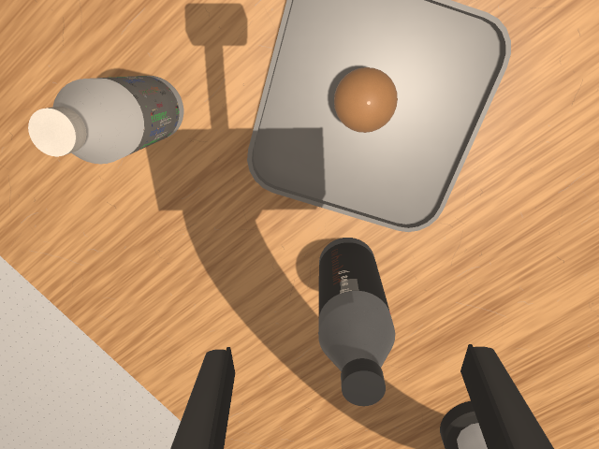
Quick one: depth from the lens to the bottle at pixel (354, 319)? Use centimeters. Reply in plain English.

The camera is separated from the bottle at pixel (354, 319) by 32.7cm.

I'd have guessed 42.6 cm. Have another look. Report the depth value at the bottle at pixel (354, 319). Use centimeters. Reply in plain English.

Seen from the camera, the bottle at pixel (354, 319) lies at a depth of 32.7cm.

